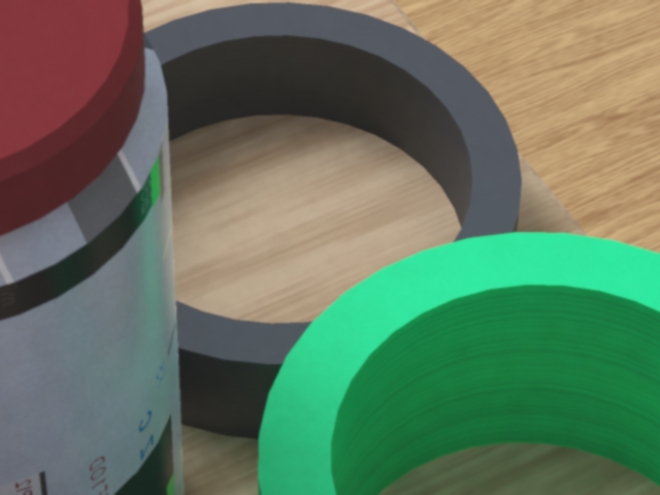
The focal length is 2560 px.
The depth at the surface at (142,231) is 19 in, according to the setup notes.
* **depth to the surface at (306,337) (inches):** 22
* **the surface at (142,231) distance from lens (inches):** 19
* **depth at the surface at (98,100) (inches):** 18
